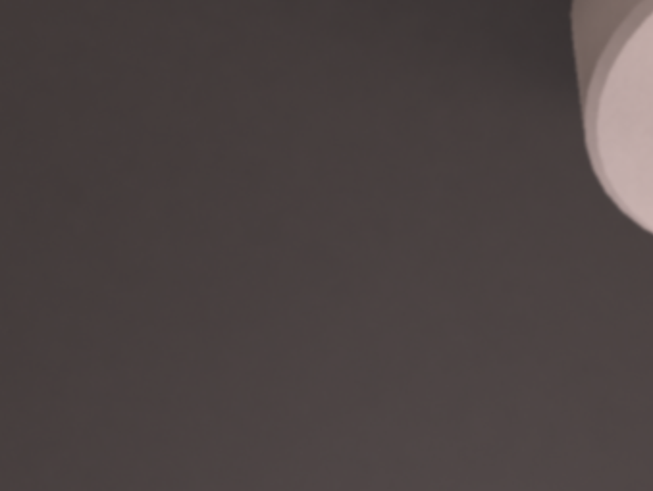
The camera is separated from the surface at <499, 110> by 12.4 centimeters.
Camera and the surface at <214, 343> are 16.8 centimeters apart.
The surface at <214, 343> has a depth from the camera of 16.8 centimeters.
